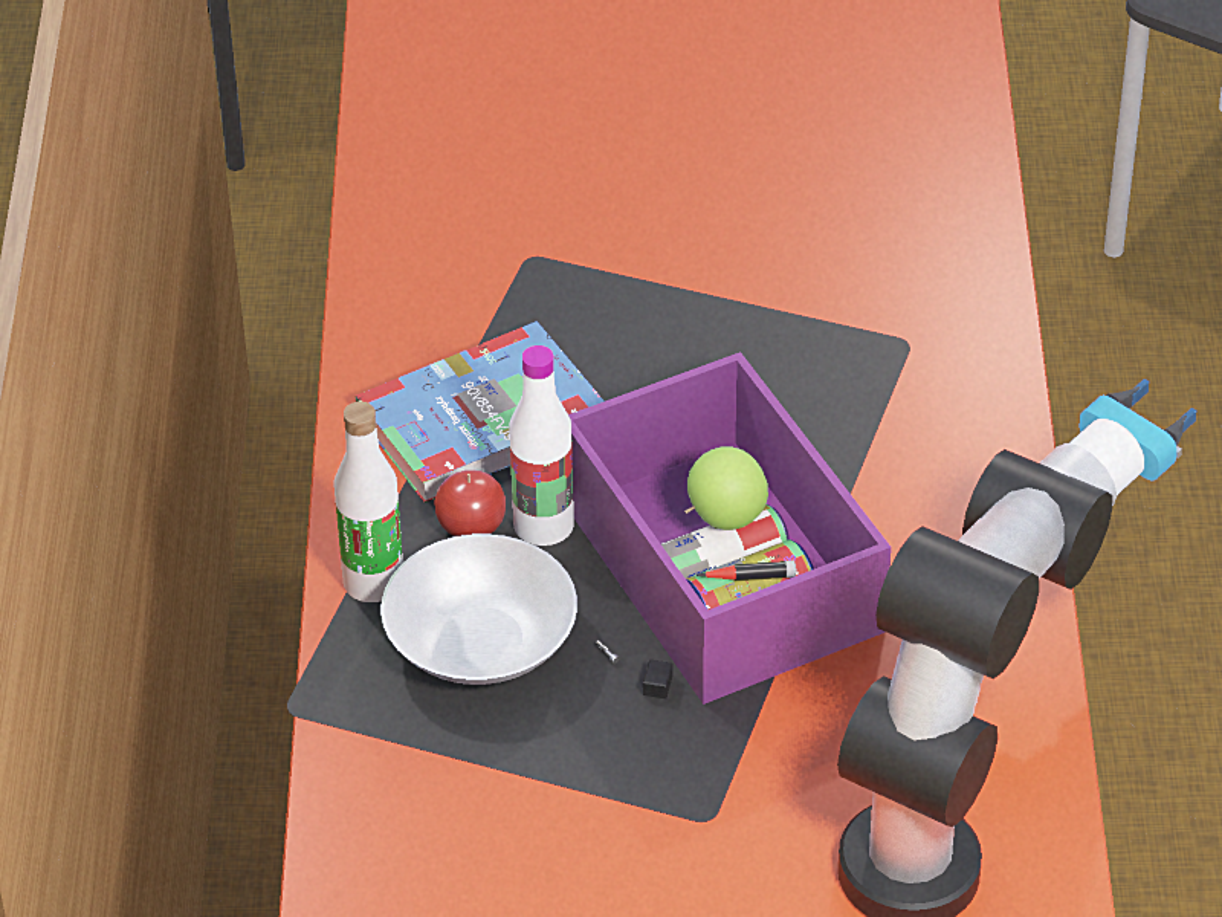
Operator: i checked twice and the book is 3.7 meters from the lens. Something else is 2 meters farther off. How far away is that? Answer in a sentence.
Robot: That would be 5.7 meters.
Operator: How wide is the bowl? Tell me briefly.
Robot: 0.19 meters
